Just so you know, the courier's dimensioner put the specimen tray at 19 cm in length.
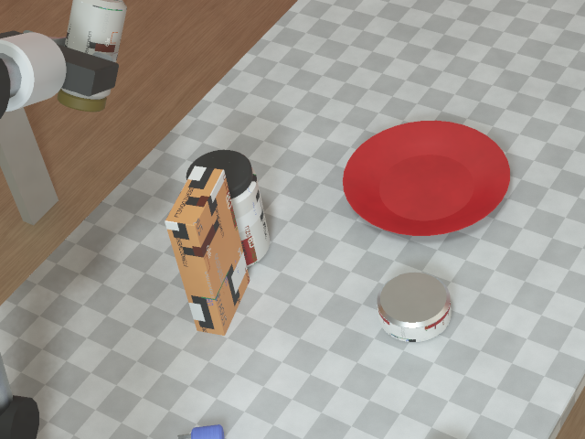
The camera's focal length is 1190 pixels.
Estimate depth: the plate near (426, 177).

Approximately 156 cm.

